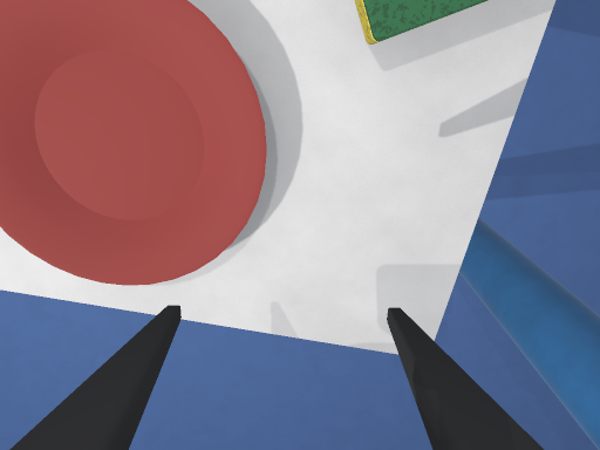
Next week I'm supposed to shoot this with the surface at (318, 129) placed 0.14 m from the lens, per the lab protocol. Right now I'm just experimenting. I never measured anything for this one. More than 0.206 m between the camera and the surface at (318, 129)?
yes
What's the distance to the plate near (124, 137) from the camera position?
0.241 m
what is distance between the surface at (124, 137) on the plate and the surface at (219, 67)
0.072 m
